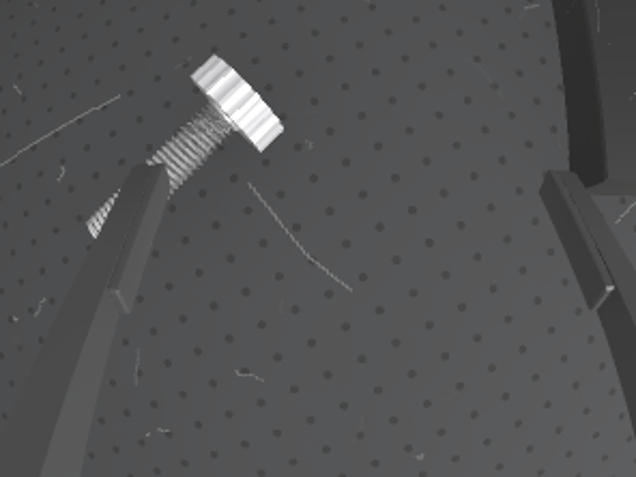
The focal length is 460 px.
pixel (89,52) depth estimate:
14 centimeters
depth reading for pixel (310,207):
13.2 centimeters
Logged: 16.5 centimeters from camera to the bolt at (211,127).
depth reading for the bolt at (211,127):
16.5 centimeters
